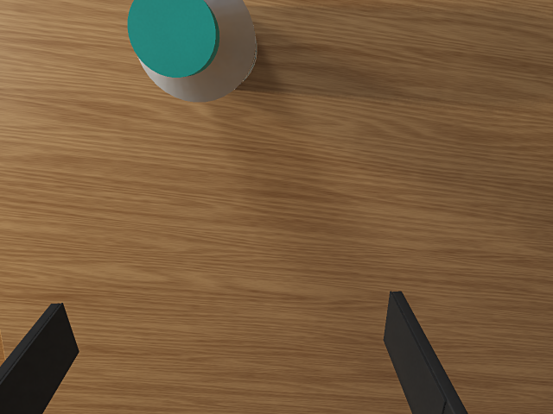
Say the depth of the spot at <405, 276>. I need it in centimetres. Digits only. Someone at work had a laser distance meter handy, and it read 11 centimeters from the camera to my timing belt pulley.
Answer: 34.7
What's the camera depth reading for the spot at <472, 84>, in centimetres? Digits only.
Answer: 28.5
